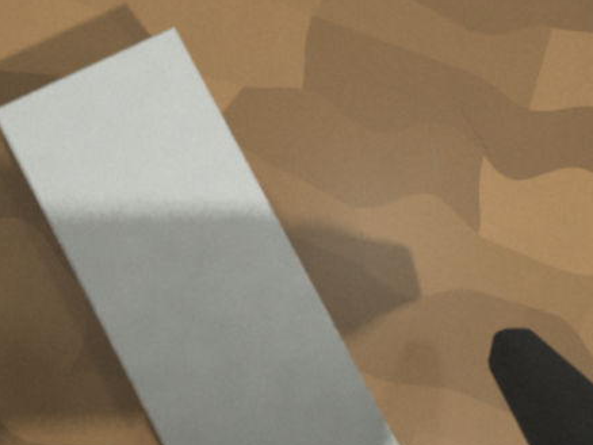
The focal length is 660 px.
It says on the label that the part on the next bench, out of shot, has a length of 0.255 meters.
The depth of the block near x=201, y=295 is 0.115 meters.
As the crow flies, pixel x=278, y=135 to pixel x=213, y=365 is 0.055 meters.
